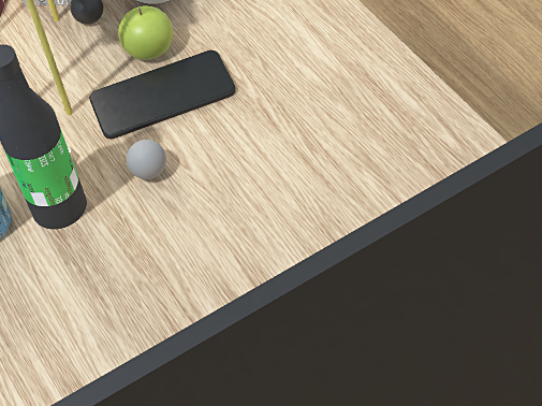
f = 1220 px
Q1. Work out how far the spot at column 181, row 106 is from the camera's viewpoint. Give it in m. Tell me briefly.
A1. About 1.356 metres.

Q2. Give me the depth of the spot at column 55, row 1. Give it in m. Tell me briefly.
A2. The depth is 1.49 metres.

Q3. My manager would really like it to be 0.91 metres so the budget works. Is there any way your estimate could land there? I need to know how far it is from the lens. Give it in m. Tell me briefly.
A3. Looks like 1.49 metres.

